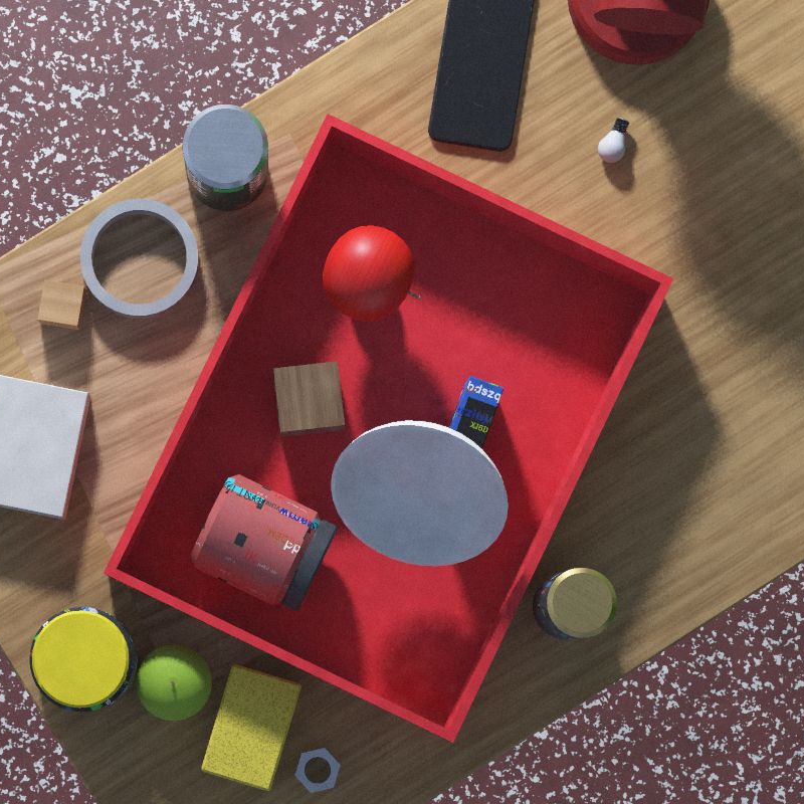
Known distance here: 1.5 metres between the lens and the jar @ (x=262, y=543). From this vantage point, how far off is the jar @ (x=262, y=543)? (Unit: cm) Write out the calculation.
Depth ~ 150.0 cm (as stated)
So the depth is 150.0 cm.
